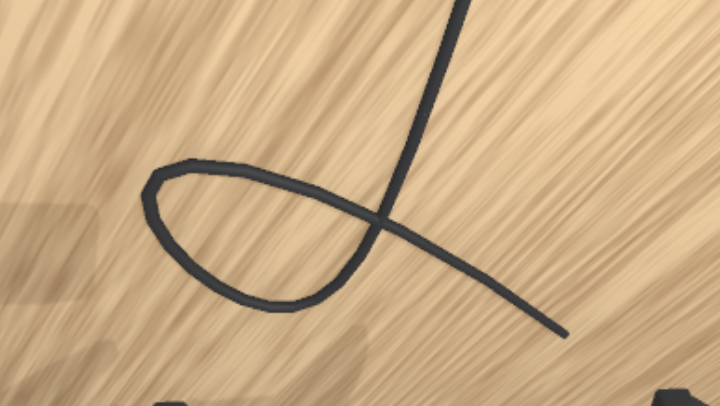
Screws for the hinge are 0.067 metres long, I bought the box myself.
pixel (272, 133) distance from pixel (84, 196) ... 0.064 metres
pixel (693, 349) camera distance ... 0.364 metres
